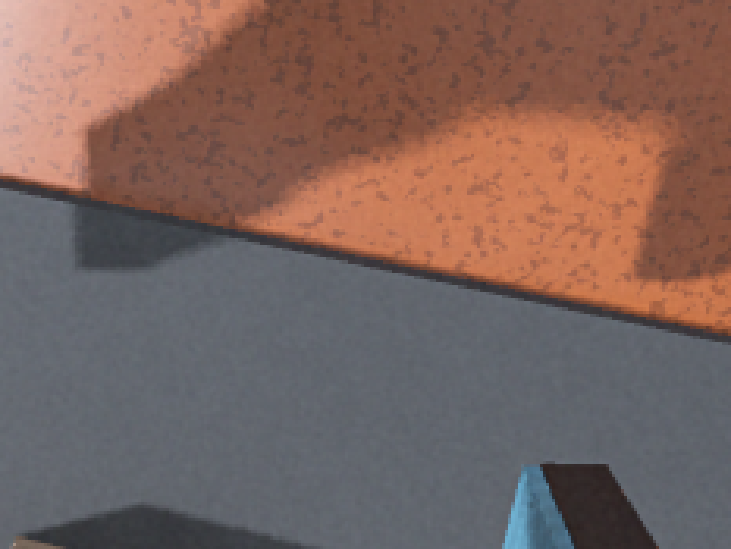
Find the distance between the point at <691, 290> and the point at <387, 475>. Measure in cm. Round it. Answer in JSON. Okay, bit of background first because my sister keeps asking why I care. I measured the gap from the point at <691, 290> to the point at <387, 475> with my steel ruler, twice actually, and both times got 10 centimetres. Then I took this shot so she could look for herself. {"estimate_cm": 10}
